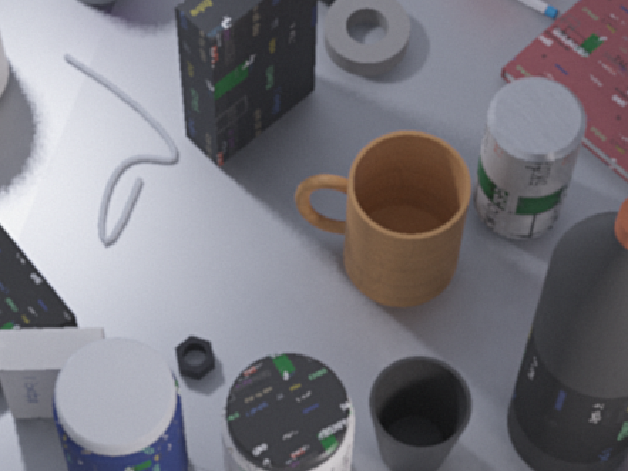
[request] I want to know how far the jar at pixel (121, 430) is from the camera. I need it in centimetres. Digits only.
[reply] 120.1
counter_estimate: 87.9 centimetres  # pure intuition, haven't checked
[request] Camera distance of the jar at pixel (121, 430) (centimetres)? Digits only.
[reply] 120.1
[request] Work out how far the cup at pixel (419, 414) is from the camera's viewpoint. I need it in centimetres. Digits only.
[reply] 135.5
